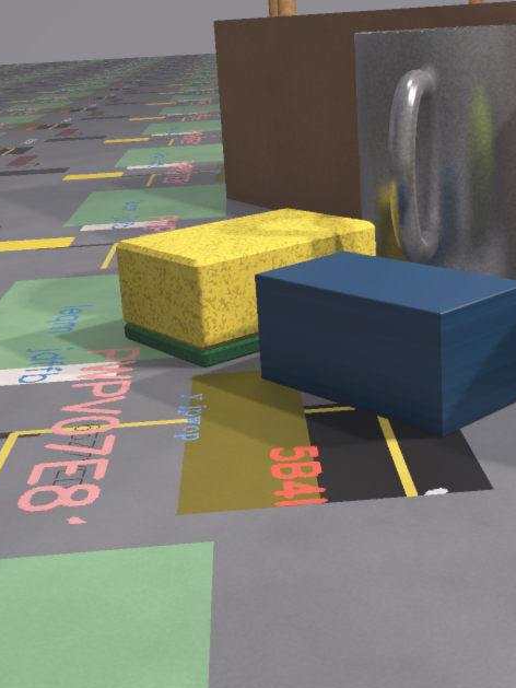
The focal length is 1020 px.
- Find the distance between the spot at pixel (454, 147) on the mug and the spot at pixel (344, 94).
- Around 18.1cm.
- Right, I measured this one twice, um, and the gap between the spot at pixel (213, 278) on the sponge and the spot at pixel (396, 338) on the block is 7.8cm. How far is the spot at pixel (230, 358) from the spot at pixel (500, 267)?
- 11.2cm
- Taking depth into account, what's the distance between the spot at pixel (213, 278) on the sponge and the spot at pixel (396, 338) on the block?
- It's 7.8cm.
